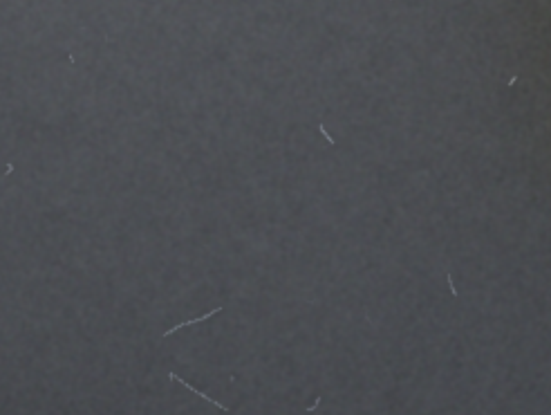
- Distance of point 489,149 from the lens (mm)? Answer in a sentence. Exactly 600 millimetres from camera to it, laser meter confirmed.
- Point 489,149 has a depth from the camera of 600 millimetres.
